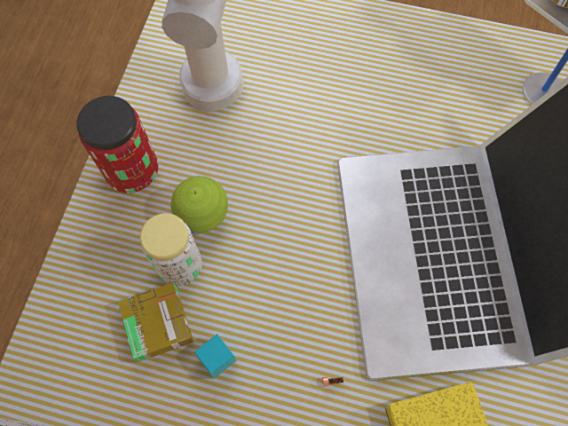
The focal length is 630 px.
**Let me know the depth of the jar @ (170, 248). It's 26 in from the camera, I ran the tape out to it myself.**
26 in

